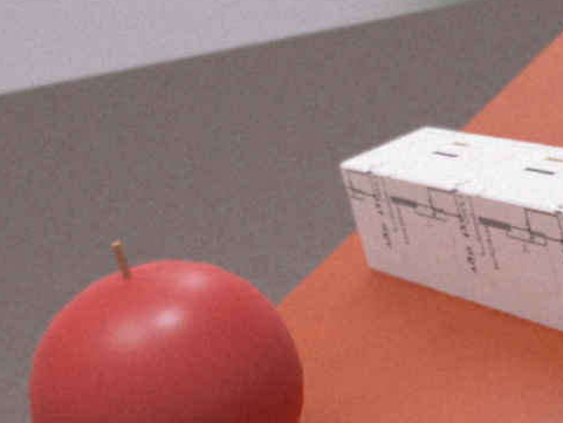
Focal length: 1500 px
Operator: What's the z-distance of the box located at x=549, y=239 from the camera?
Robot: 451 mm
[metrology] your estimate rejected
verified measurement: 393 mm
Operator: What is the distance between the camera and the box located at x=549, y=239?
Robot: 393 mm
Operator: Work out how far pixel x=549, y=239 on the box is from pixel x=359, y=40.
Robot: 4238 mm
